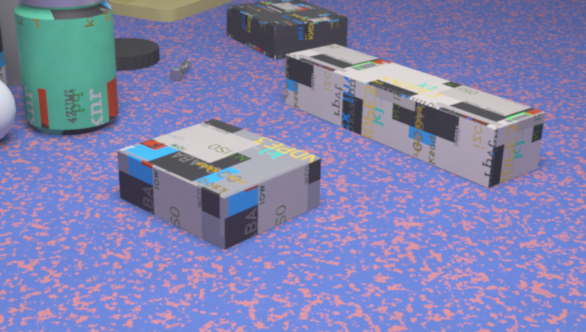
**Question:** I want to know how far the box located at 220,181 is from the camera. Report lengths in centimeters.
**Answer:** 43 cm

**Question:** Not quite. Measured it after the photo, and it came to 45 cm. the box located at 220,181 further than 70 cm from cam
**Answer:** no

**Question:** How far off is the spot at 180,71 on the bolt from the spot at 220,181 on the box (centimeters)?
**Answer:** 26 cm

